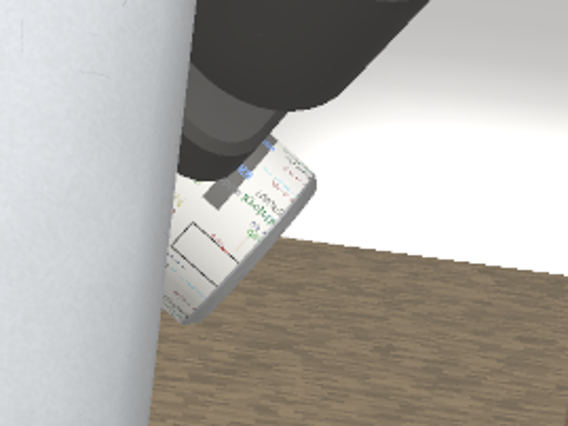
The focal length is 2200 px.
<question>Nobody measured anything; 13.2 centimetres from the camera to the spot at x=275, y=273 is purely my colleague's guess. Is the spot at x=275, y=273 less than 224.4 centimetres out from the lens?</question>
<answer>No.</answer>
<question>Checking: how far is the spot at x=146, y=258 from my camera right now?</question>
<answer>29.1 centimetres.</answer>
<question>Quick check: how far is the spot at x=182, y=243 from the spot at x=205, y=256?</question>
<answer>0.9 centimetres.</answer>
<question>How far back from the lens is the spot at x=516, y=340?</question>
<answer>424.6 centimetres.</answer>
